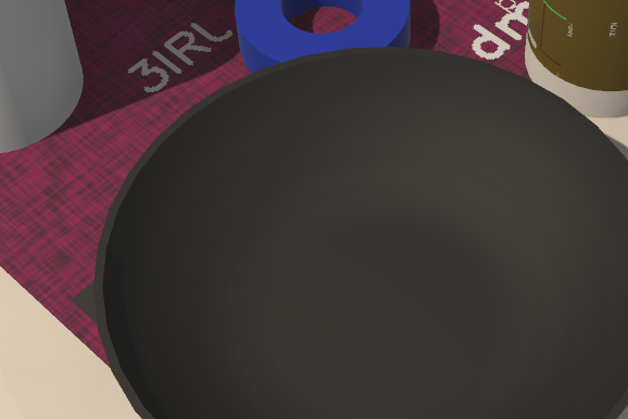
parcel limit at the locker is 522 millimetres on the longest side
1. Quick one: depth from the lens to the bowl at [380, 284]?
Approximately 544 millimetres.
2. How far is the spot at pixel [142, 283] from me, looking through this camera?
That's 525 millimetres.
